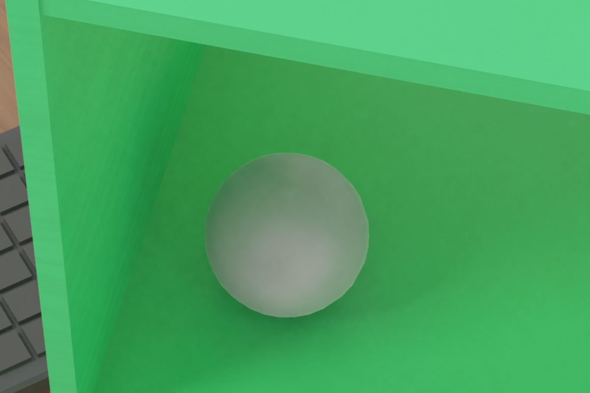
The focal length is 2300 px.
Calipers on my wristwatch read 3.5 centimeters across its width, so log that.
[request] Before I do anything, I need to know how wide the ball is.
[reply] 4.2 centimeters
